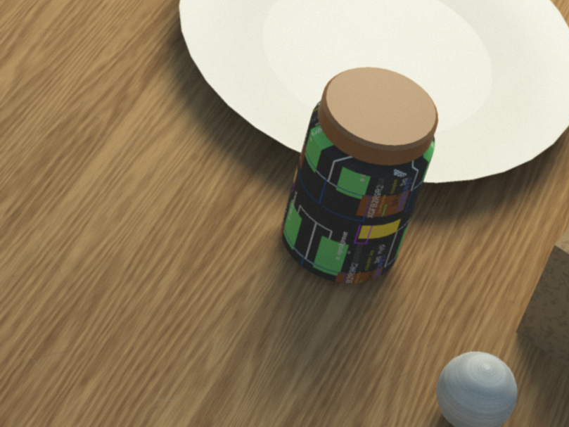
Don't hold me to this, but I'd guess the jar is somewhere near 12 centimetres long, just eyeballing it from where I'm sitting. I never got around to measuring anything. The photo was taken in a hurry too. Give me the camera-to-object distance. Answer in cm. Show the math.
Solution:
Actual size ≈ 12.3 cm
Edge pixels: (324, 277), (393, 71)
Size in pixels = sqrt((393 - 324)^2 + (277 - 71)^2) = 217 px
Focal length ≈ 1690 px
Depth = focal length * actual size / size in pixels = 1690 * 12.3 / 217 = 95.8 cm
